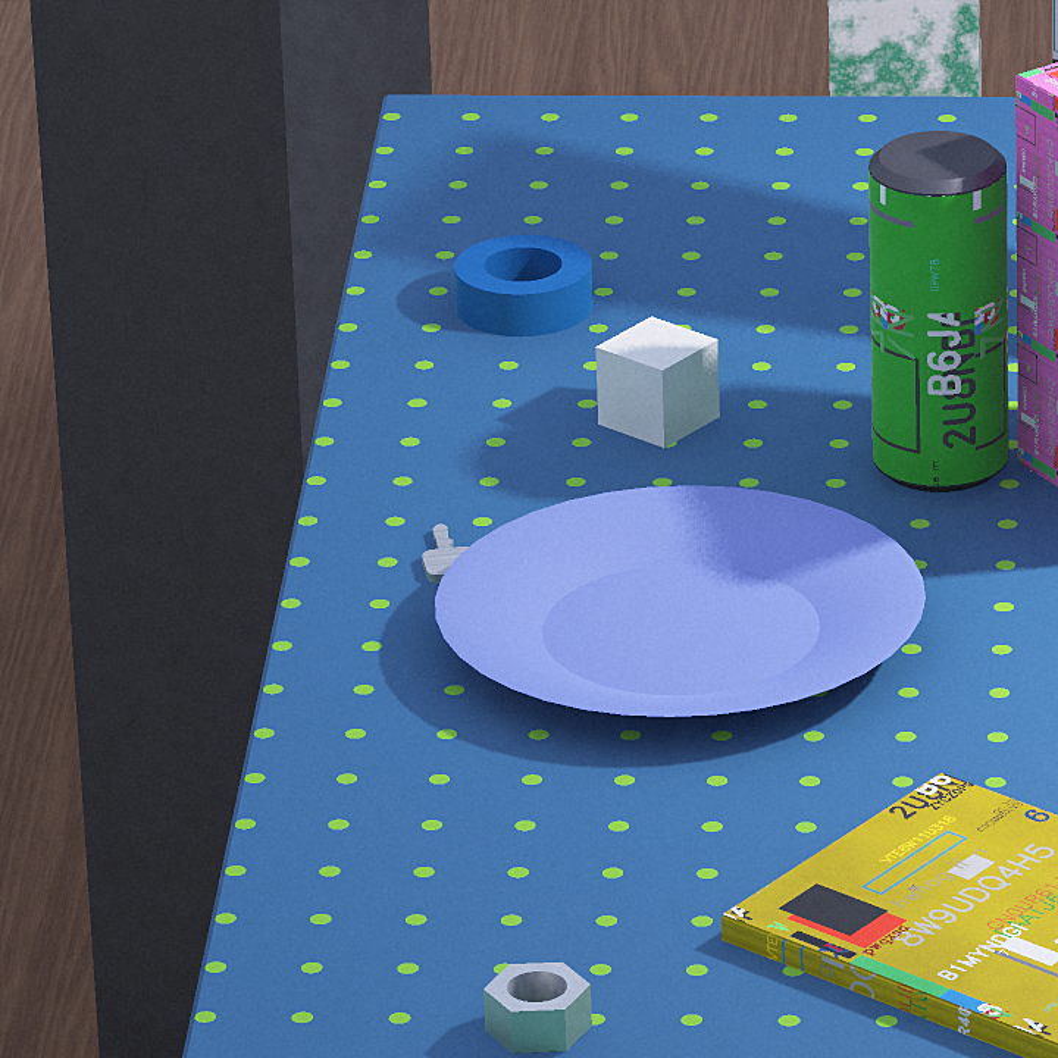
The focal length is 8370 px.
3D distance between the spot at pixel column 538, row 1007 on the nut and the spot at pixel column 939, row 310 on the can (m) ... 0.4
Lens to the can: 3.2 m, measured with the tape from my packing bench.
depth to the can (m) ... 3.2
